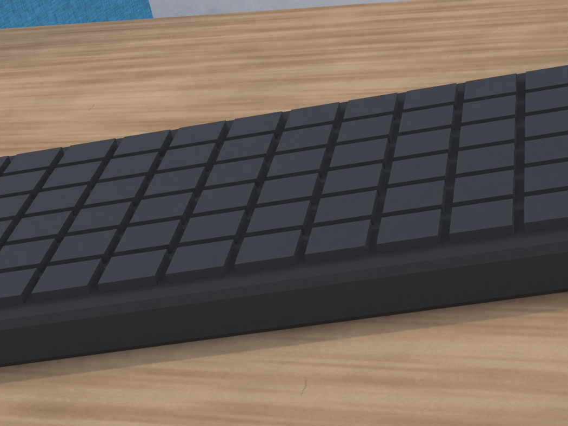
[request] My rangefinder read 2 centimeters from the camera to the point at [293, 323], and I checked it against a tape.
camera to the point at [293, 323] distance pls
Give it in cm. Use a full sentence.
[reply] It looks closer to 42 centimeters, so I'd double-check that 2 centimeters.
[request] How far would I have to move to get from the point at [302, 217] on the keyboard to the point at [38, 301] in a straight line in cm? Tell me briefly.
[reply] approx 7.5 centimeters
